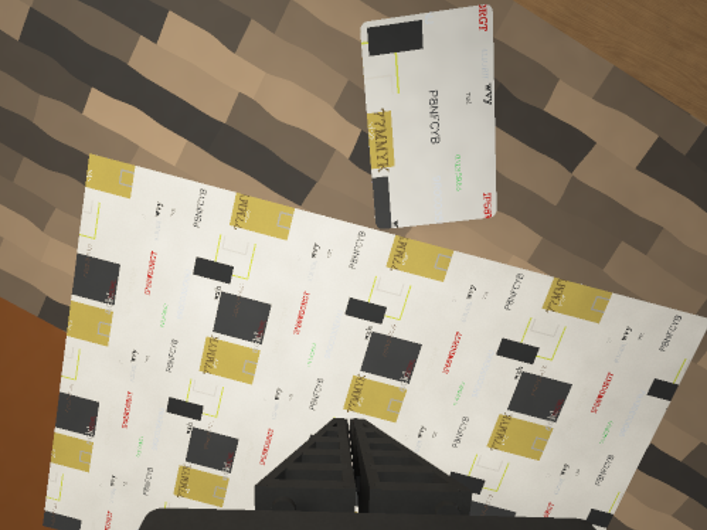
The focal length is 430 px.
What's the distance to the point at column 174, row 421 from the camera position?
8.4 in, roughly.
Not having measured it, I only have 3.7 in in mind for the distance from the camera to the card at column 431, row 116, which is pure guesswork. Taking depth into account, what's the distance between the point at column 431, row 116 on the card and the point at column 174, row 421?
Roughly 7.6 in.
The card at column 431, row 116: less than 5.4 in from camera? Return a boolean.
False
